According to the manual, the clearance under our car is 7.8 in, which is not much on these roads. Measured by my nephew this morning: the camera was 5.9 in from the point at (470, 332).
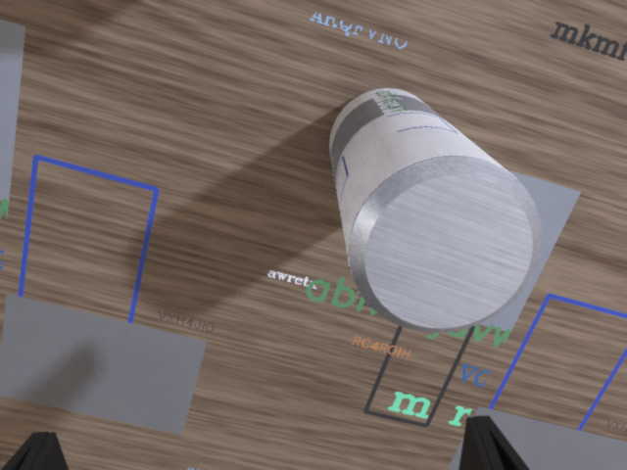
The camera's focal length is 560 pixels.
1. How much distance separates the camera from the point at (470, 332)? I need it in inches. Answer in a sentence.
That's 5.9 in.
